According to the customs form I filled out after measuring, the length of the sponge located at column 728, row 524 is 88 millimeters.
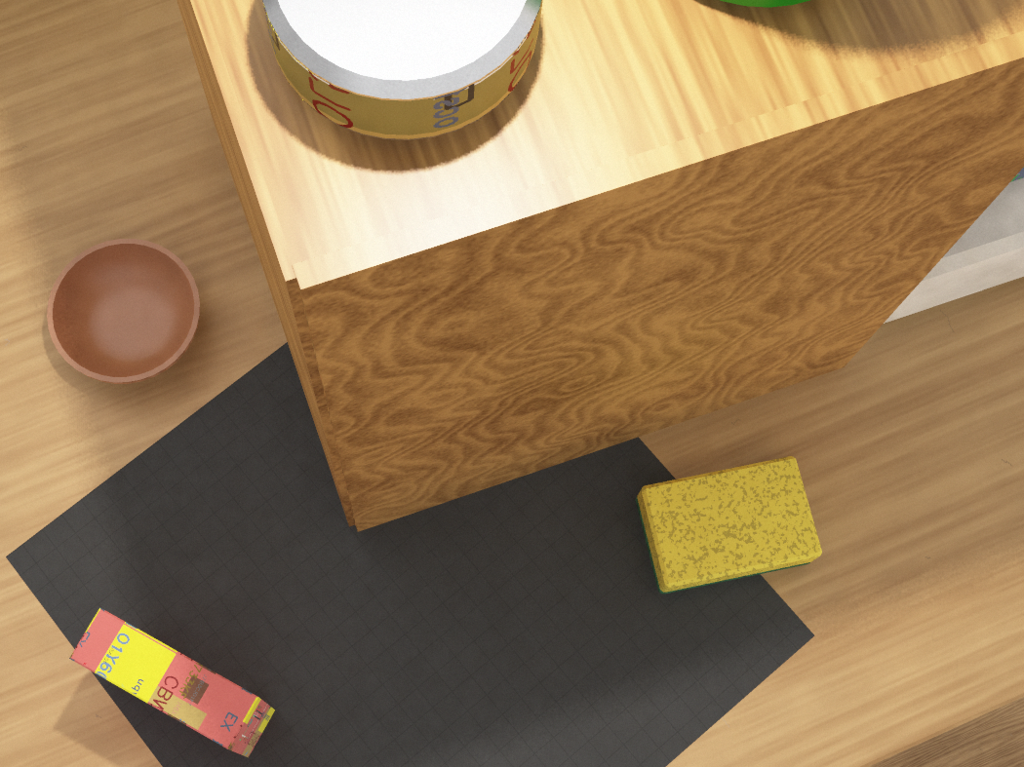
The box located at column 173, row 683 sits 715 millimeters from the camera.
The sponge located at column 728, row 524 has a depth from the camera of 793 millimeters.
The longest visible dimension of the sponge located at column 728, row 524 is 88 millimeters.
